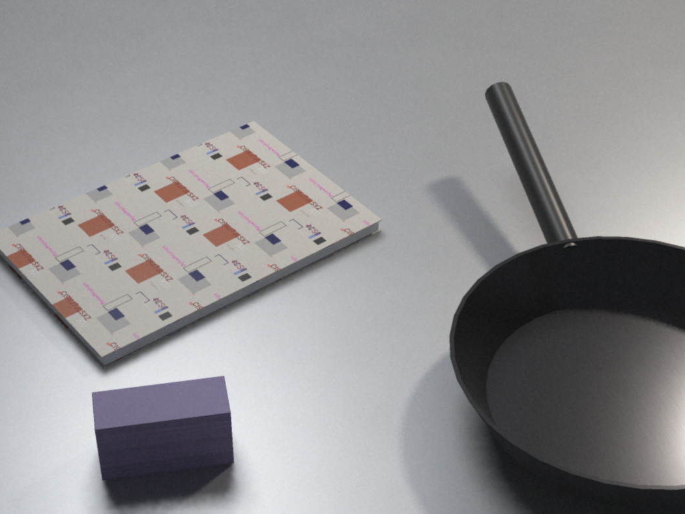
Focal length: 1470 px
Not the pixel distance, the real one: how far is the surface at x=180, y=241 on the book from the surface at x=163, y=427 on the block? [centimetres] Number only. 22.5
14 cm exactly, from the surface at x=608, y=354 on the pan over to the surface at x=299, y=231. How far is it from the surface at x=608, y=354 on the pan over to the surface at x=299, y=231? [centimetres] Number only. 14
